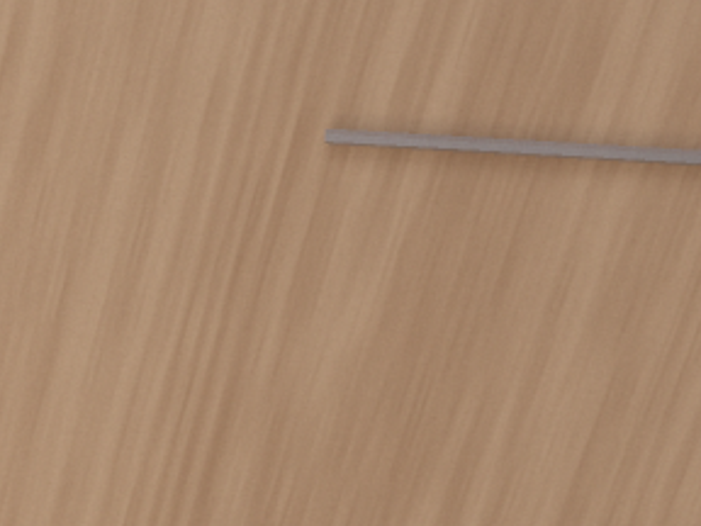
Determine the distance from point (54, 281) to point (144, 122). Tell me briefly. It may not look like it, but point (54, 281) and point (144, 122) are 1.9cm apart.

Using the given value, 1.9cm.

